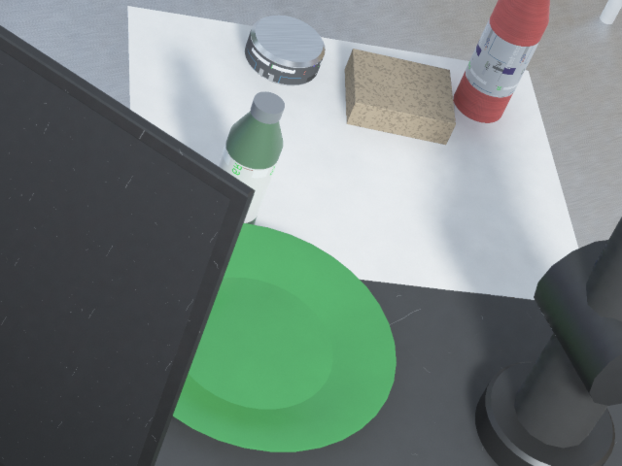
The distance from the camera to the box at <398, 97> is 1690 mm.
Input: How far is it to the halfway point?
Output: 845 mm
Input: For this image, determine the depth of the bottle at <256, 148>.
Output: 1447 mm
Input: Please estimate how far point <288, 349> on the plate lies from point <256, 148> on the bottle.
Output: 190 mm
